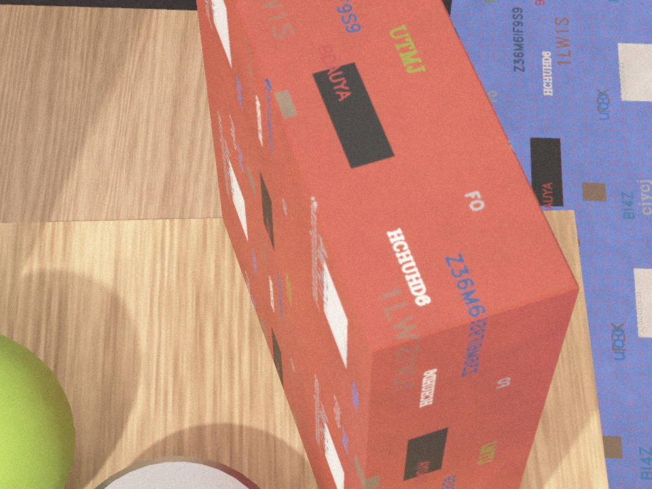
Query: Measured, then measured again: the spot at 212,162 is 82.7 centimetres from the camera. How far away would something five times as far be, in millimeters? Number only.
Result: 4135
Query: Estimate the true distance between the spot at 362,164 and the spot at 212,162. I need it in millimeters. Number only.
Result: 329
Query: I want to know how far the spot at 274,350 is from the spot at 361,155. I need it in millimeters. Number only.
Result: 252
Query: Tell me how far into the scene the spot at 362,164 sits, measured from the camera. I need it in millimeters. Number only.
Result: 507
